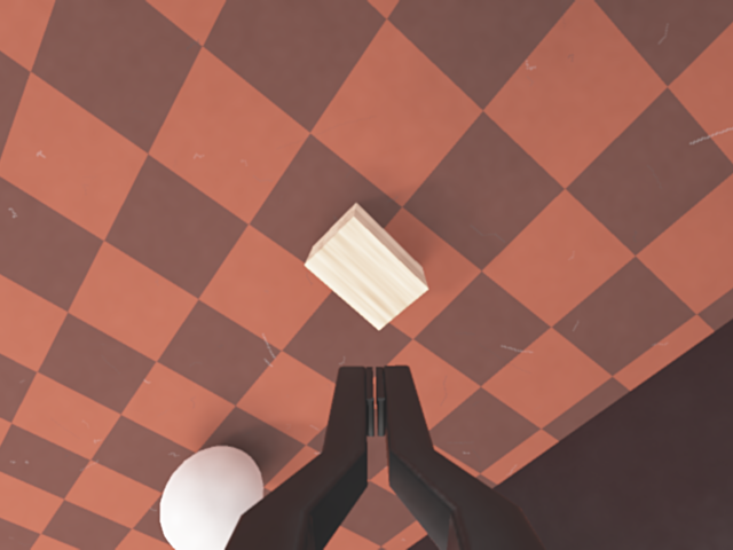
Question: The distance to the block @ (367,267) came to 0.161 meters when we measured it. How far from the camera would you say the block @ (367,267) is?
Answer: 0.161 meters

